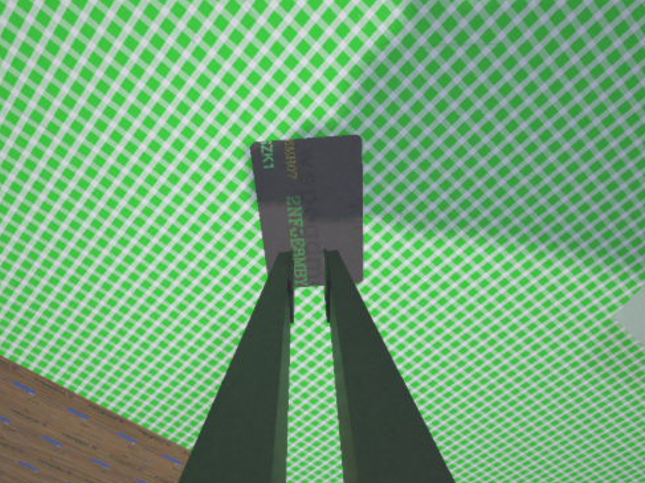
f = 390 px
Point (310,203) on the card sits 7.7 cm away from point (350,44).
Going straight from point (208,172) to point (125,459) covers 173.6 cm.
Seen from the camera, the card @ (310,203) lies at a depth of 20 cm.
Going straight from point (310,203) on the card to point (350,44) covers 7.7 cm.
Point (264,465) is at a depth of 6.5 cm.
